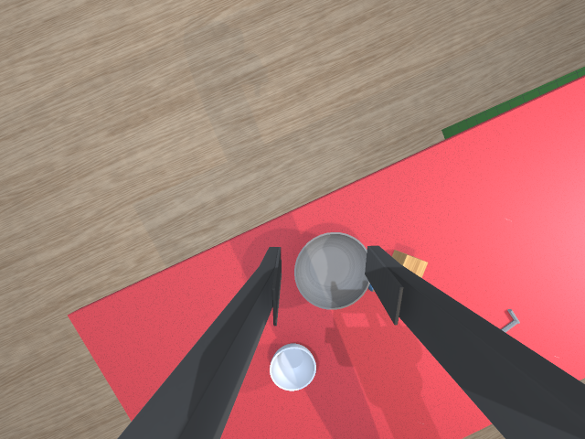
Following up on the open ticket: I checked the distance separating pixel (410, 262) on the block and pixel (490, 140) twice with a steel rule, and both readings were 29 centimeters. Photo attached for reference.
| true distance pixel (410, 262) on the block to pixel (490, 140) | 29 centimeters |
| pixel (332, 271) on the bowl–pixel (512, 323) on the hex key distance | 40 centimeters |
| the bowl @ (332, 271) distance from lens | 42 centimeters |
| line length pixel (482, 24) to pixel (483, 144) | 149 centimeters |
